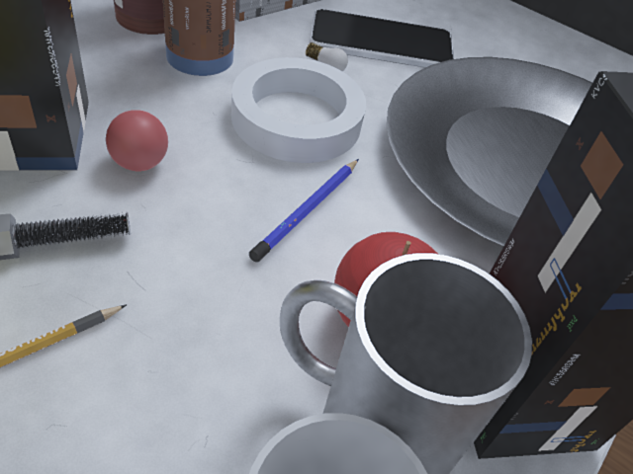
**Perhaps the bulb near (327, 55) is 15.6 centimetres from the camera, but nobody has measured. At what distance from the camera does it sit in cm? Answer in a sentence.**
The depth of the bulb near (327, 55) is 54.8 centimetres.

